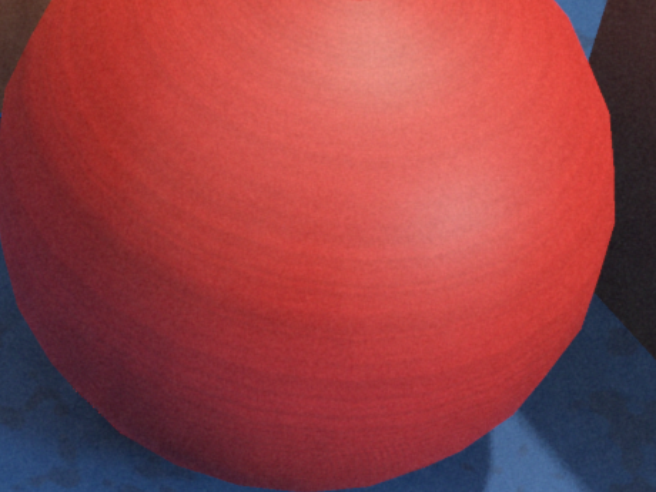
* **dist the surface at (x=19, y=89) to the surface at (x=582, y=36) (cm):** 13.2
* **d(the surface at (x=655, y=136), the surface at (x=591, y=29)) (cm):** 7
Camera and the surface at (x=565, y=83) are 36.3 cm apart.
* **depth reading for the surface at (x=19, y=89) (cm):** 36.8
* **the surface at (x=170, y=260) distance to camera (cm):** 34.6
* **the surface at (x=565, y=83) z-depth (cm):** 36.3
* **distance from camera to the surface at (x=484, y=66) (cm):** 35.3
